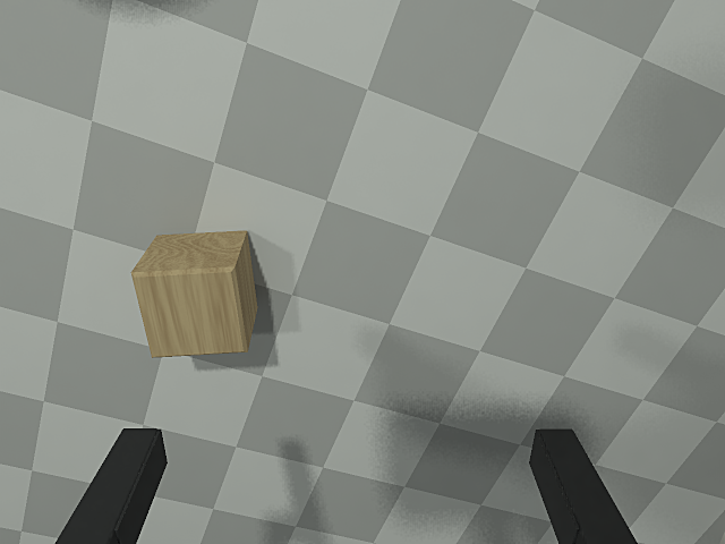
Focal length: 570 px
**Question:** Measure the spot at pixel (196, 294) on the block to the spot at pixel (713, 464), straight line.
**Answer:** around 27.7 cm

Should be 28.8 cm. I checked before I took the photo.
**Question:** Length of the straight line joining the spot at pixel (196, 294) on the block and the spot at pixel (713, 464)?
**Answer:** 28.8 cm

